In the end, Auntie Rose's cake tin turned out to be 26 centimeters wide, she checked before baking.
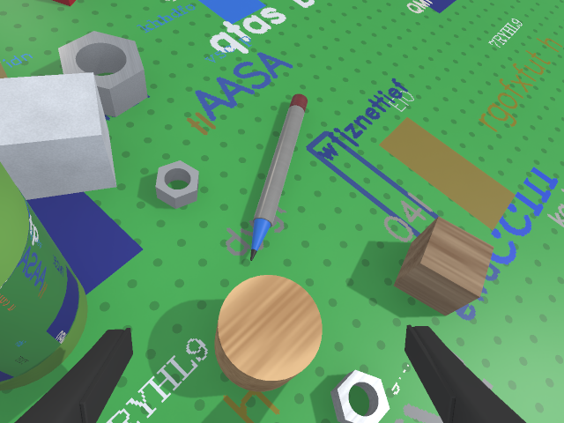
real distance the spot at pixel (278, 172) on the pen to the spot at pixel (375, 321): 9 centimeters
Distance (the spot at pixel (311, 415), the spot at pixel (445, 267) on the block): 8 centimeters
